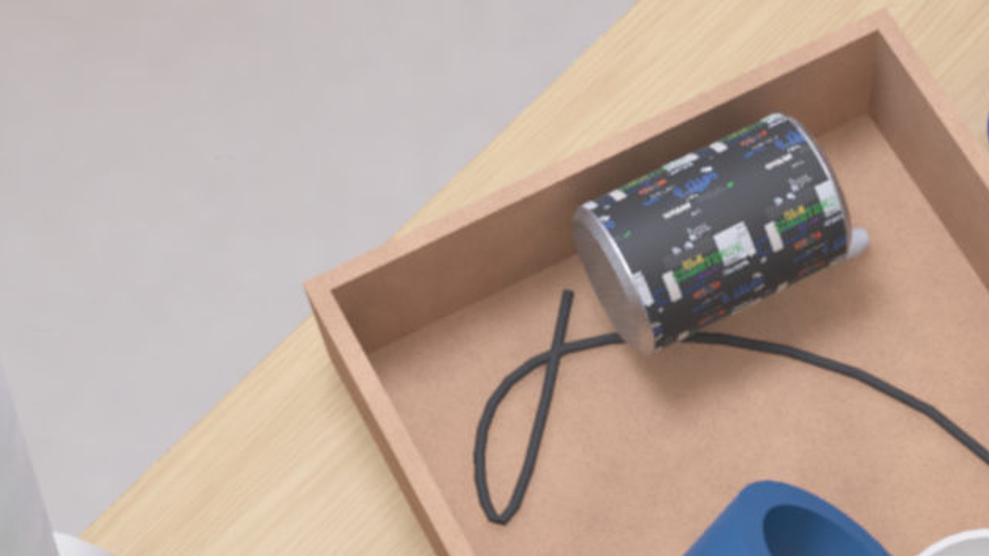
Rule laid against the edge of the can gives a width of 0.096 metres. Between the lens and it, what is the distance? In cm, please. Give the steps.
Actual size ≈ 9.6 cm, as given
Edge pixels: (679, 160), (750, 305)
Apparent size = √((750 - 679)² + (305 - 160)²) = 161 px
Focal length ≈ 2170 px
Distance = focal length · actual size / apparent size = 2170 · 9.6 / 161 = 129.4 cm
